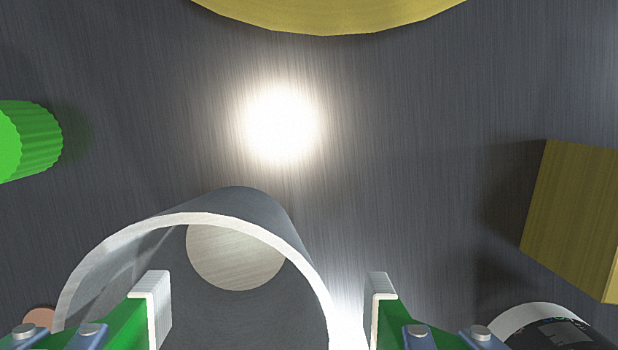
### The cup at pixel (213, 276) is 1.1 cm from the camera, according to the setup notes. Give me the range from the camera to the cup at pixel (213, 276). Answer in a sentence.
I think there's been a mix-up: it looks like 19.3 cm, not 1.1 cm.

